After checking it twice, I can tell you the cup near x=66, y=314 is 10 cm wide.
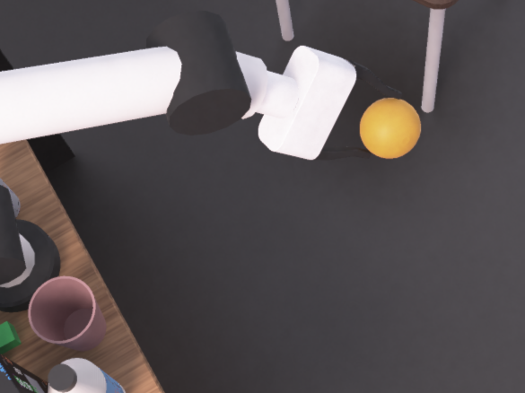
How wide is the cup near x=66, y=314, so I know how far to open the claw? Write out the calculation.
Real span = 10.0 cm (given)
There's nothing to calculate: the width is 10.0 cm.
